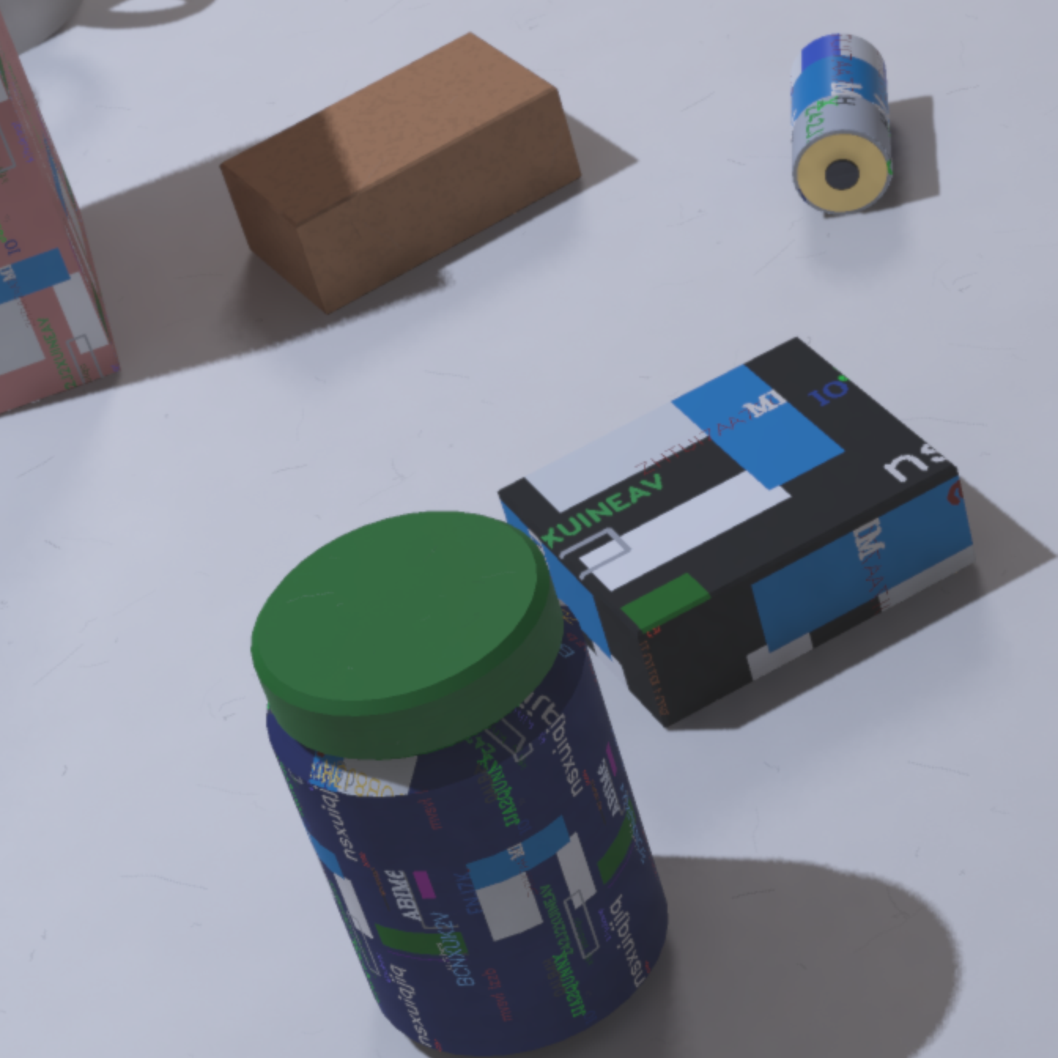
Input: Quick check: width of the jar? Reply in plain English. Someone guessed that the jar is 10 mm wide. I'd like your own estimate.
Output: I'd say 63 mm.
